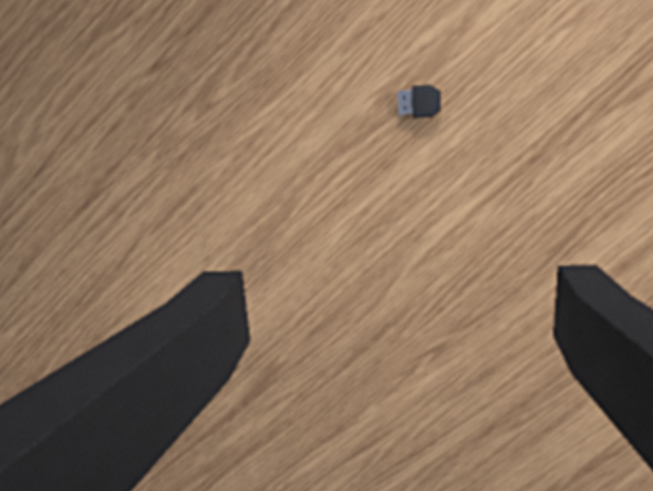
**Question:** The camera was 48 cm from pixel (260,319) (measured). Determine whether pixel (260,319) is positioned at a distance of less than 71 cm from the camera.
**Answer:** yes

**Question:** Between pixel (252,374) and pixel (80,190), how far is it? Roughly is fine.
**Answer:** It comes to 20 cm.

